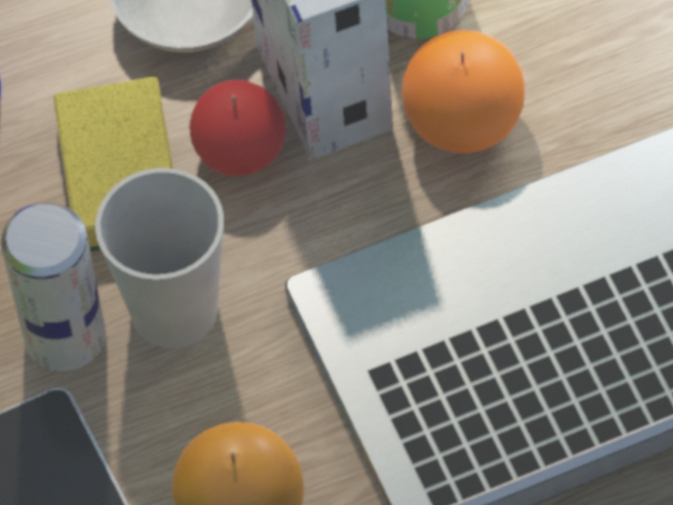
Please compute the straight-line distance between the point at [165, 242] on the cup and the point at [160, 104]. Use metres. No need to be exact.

0.1

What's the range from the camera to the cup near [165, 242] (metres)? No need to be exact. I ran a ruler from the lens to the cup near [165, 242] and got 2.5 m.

2.5

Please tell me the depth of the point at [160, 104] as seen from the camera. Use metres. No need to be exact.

2.6

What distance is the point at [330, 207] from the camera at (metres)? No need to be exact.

2.6

